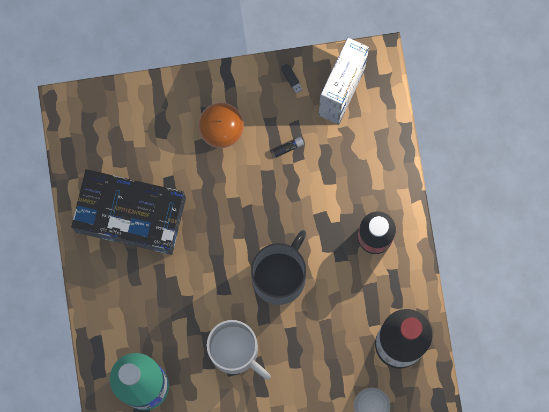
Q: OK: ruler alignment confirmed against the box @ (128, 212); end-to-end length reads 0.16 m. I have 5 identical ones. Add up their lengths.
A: That comes to 0.8 m.
